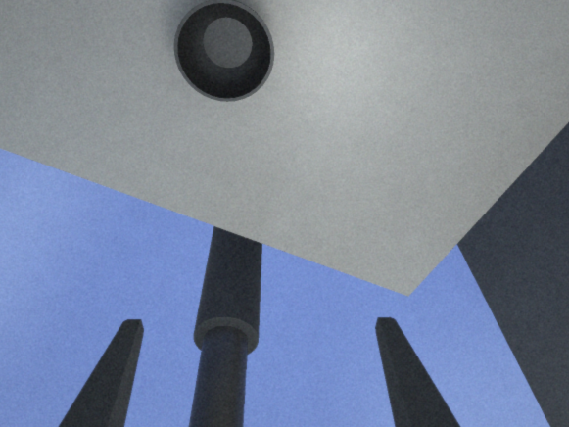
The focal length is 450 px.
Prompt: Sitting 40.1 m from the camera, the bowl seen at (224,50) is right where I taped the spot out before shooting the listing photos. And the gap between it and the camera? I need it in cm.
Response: That 40.1 m doesn't fit this picture. I'd estimate 40.1 cm.

